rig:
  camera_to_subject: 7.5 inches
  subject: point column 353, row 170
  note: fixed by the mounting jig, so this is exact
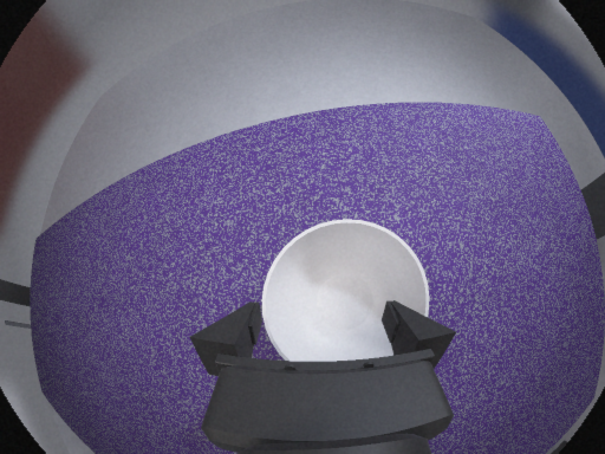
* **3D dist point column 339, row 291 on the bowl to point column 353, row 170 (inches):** 4.3
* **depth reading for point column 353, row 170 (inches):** 7.5
